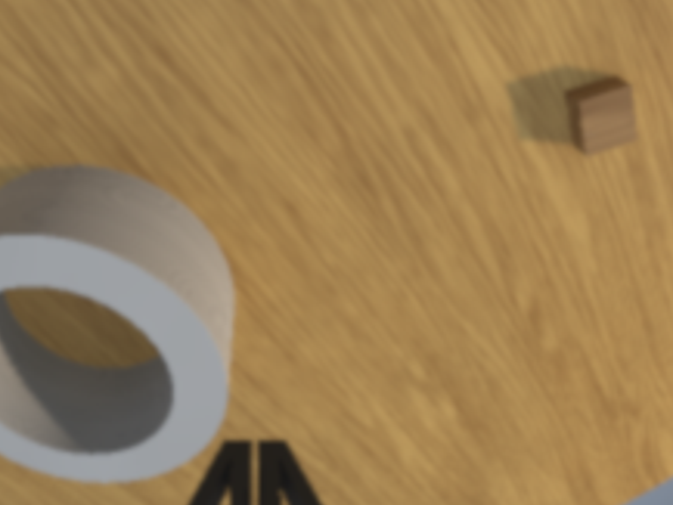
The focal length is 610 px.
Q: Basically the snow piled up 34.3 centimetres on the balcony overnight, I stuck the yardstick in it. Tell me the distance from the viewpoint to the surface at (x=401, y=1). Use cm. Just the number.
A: 17.5
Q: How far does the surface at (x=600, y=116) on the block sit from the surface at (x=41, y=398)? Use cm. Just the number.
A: 22.9
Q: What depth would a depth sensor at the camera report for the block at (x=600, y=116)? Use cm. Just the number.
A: 18.9
